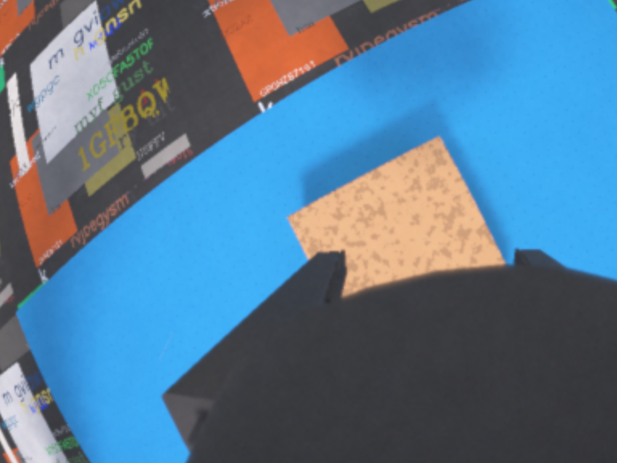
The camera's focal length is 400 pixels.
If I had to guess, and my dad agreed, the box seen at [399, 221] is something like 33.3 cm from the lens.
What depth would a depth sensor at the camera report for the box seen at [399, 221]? 19.1 cm.
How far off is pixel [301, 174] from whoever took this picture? 23.8 cm.
